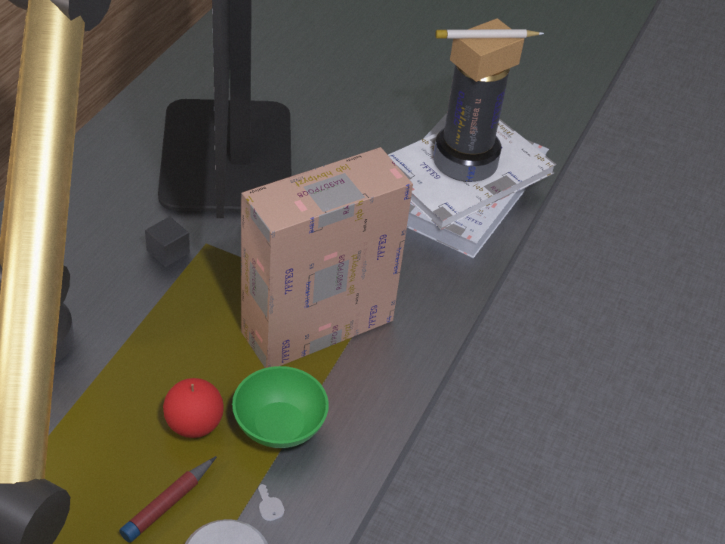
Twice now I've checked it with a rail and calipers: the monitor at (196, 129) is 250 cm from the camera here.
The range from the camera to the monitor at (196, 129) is 250 cm.
